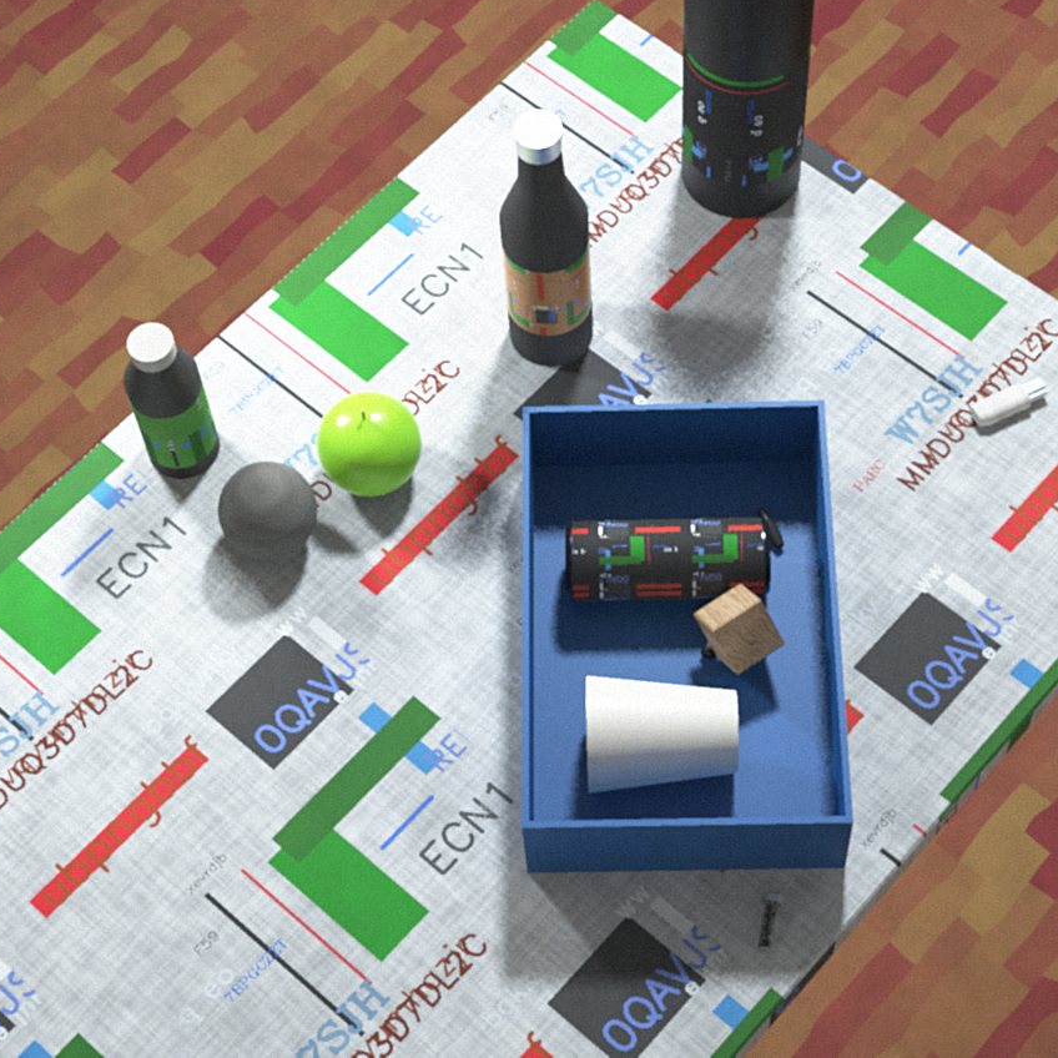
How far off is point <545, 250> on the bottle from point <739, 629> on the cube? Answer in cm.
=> ~28 centimeters
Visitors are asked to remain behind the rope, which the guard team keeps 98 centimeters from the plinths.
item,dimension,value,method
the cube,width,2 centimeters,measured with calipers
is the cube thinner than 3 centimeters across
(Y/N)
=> Y
